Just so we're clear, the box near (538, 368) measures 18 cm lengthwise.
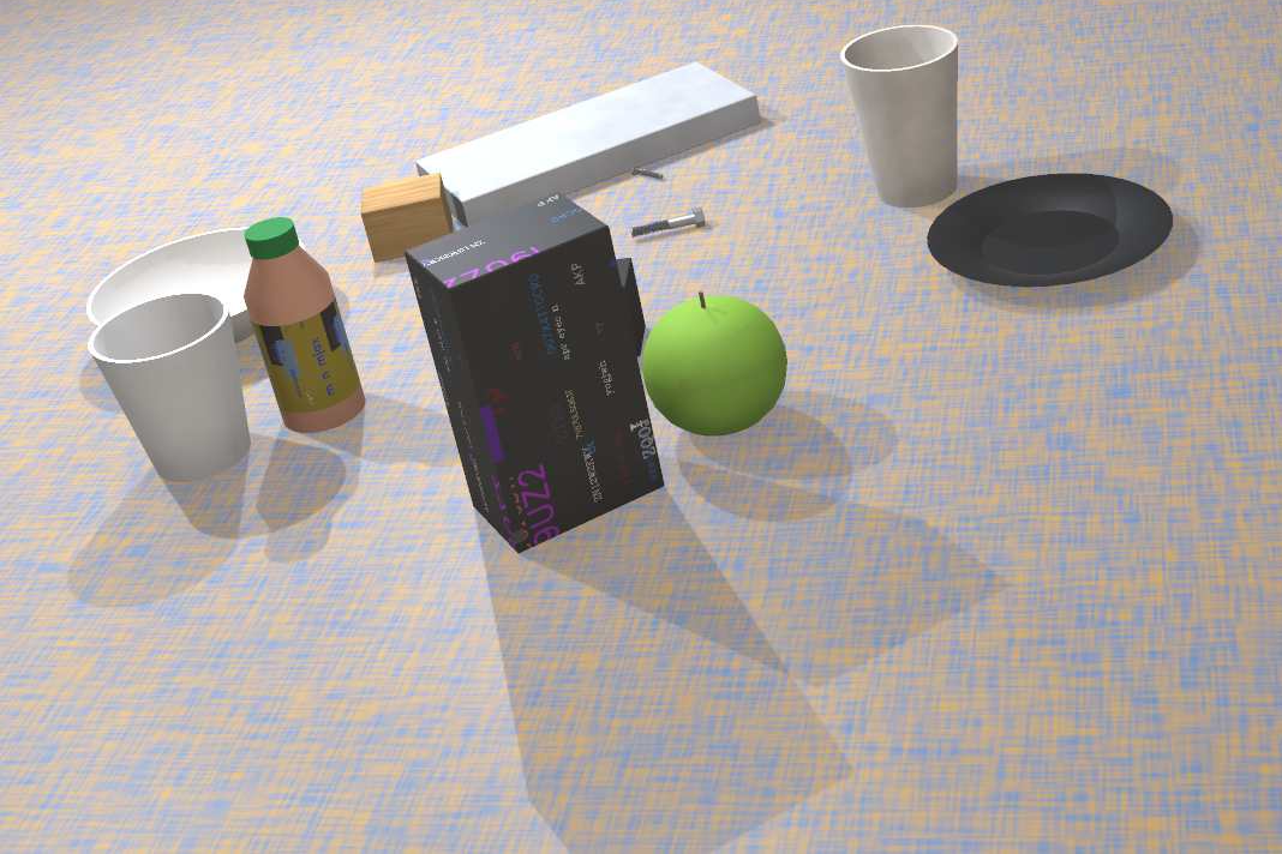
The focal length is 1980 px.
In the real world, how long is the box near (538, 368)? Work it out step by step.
Physical size = 18.0 cm (your figure)
There's nothing to calculate: the length is 18.0 cm.
